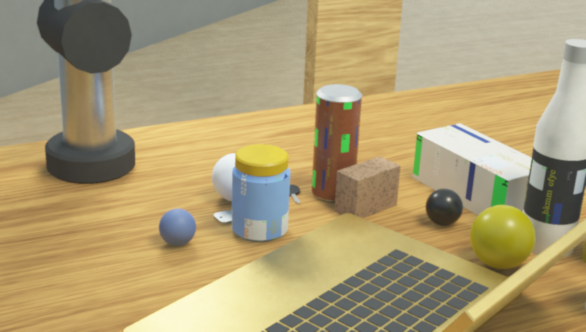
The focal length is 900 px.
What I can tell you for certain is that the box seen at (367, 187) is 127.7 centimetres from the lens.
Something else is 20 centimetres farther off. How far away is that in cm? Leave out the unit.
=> 147.7
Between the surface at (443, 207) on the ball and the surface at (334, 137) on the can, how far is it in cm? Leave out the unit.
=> 18.4
